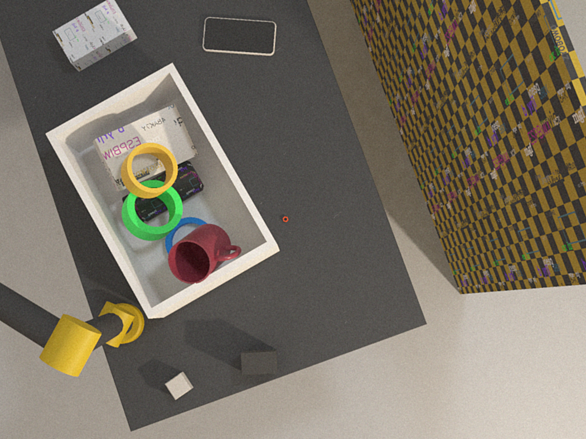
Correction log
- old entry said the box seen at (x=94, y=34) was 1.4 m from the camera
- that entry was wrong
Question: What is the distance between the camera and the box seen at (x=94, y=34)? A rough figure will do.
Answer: ~1.7 m.

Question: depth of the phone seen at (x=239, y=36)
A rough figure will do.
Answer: ~1.7 m.

